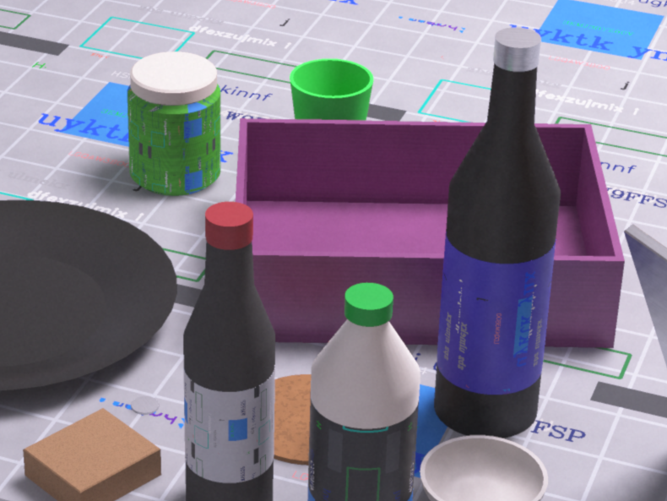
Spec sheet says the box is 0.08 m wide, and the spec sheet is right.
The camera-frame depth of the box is 1.42 m.
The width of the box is 0.08 m.
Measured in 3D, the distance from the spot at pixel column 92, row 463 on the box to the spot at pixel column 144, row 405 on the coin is 0.11 m.
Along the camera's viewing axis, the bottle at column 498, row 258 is 1.4 m out.
